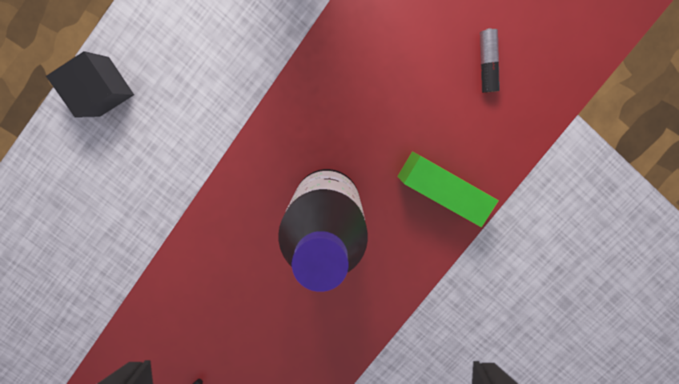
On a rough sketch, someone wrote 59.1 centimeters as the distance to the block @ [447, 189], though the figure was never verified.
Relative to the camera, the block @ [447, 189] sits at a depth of 34.4 centimeters.
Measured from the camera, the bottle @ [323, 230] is 24 centimeters away.
